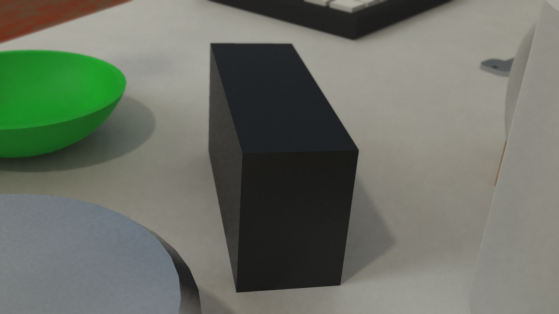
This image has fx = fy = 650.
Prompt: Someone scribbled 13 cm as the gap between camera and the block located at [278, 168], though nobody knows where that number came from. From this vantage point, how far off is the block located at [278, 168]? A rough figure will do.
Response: ~16 cm

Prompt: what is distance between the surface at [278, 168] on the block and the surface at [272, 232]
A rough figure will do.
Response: ~2 cm

